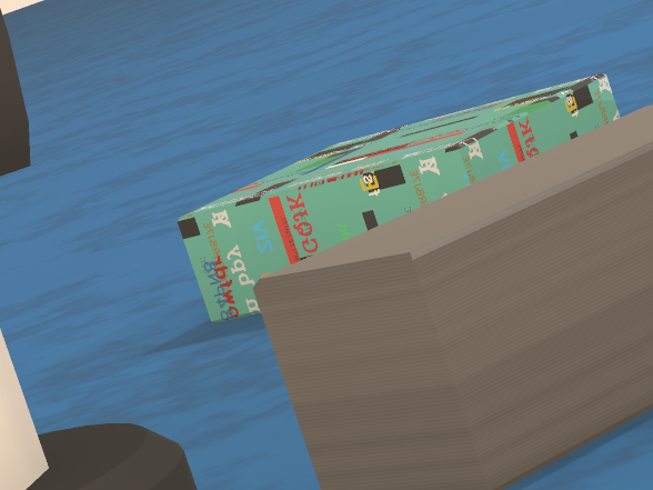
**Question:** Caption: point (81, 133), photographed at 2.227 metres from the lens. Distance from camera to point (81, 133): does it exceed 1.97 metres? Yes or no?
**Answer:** Yes

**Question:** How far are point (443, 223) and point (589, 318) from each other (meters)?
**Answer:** The distance from point (443, 223) to point (589, 318) is 0.036 metres.

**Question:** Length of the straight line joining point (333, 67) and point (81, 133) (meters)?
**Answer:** The 3D distance between point (333, 67) and point (81, 133) comes to 0.26 metres.

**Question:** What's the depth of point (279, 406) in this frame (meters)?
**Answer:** The range from the camera to point (279, 406) is 0.821 metres.

